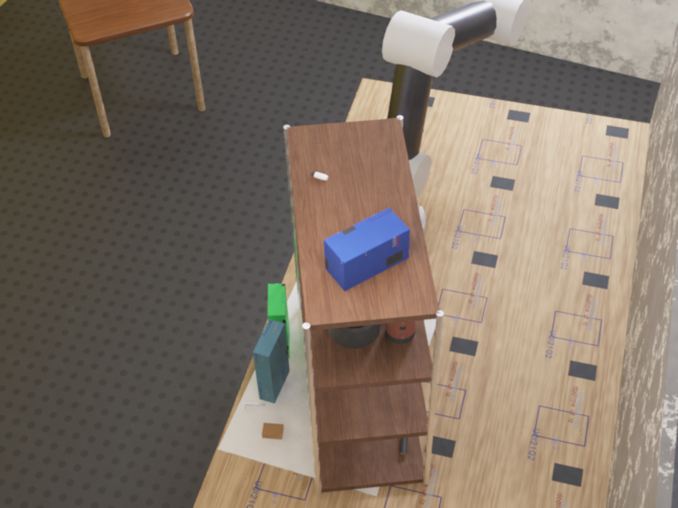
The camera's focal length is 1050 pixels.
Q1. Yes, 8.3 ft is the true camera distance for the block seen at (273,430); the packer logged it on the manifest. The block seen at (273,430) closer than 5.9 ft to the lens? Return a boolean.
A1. False

